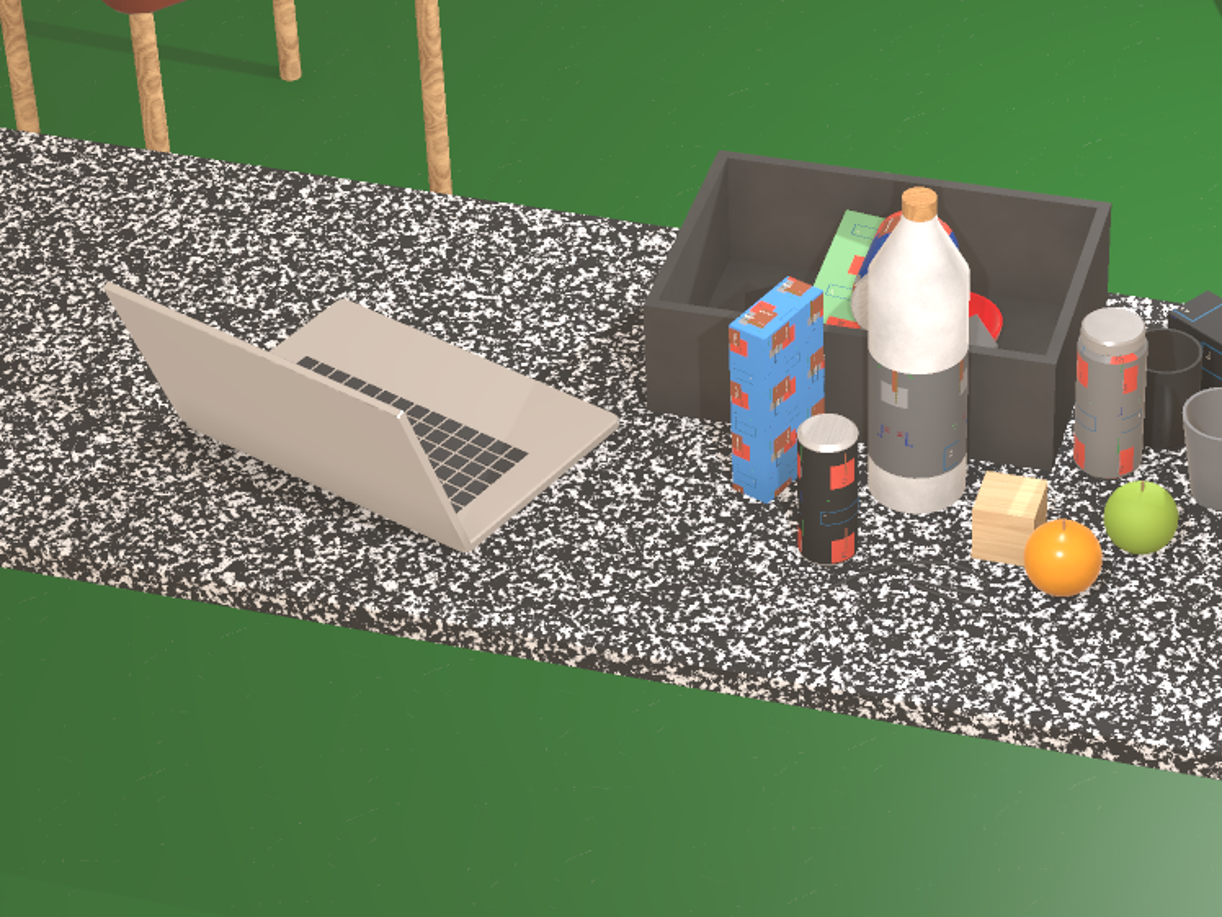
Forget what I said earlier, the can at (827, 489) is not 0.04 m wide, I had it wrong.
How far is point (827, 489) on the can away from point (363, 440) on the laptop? About 0.4 m, straight-line.
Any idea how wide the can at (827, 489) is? I'd put it at 0.05 m.
